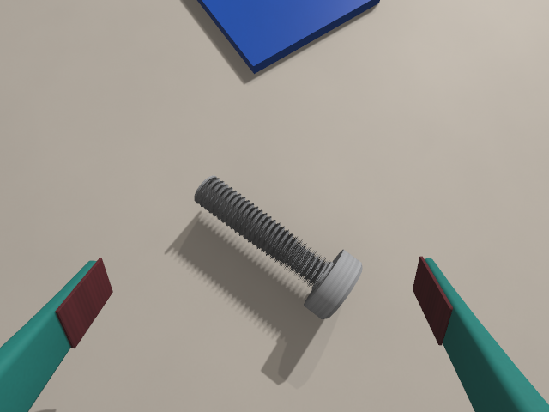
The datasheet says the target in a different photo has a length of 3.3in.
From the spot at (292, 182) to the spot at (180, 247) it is 2.6in.
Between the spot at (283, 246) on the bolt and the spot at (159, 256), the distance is 2.5in.
